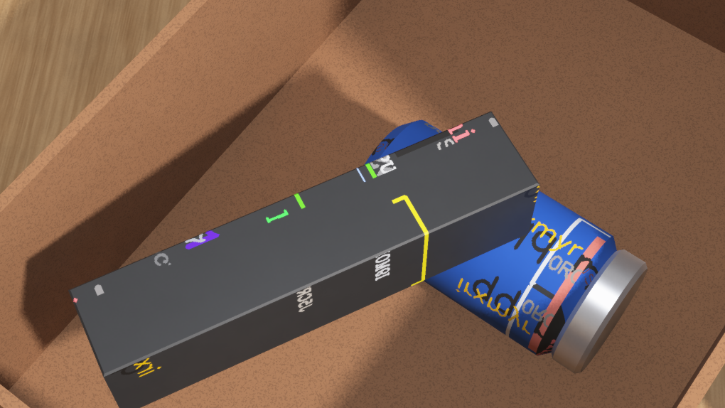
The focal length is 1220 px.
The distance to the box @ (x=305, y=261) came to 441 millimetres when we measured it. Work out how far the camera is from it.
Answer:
The camera is 441 millimetres from the box @ (x=305, y=261).
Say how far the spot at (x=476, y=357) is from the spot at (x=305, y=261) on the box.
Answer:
It comes to 122 millimetres.
